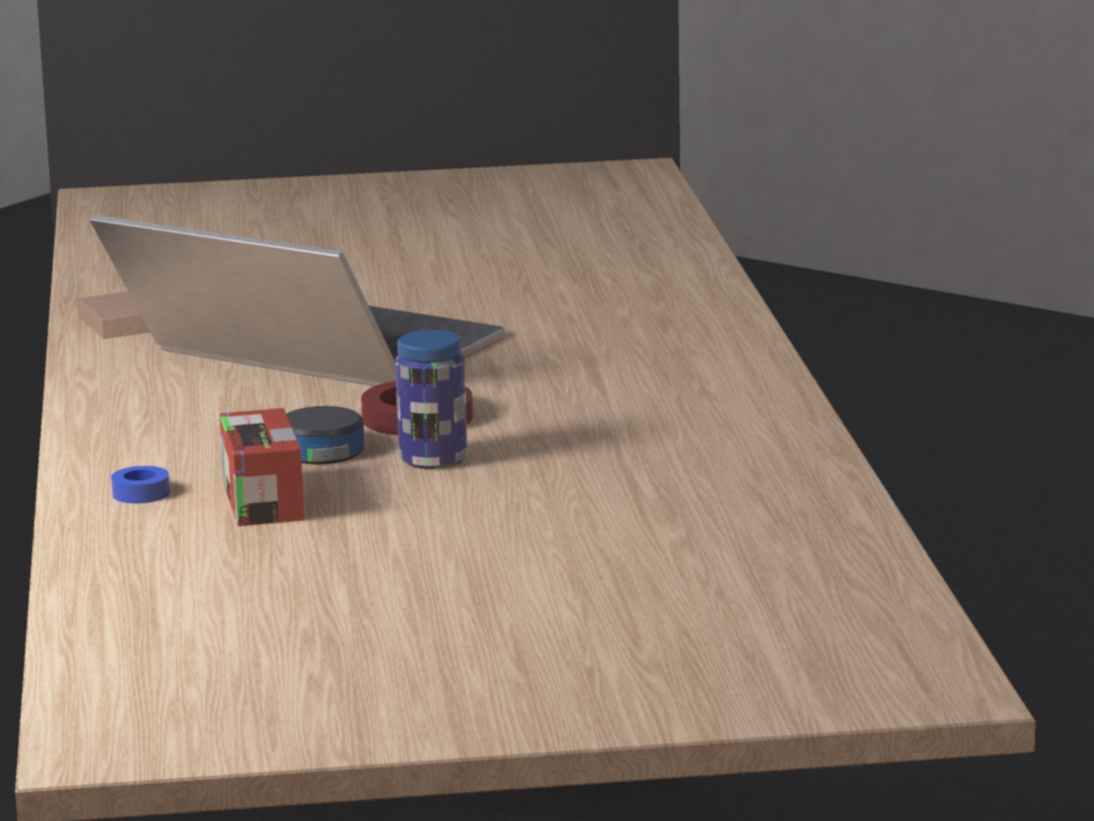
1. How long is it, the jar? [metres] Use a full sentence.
The longest visible dimension of the jar is 0.13 meters.
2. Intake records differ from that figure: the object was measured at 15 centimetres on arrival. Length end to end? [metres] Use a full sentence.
The span of the jar along its longest direction is 0.15 meters.
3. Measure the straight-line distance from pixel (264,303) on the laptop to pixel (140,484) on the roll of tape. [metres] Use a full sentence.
Pixel (264,303) on the laptop and pixel (140,484) on the roll of tape are 0.41 meters apart.
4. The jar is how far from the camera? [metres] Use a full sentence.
The jar has a depth from the camera of 3.59 meters.
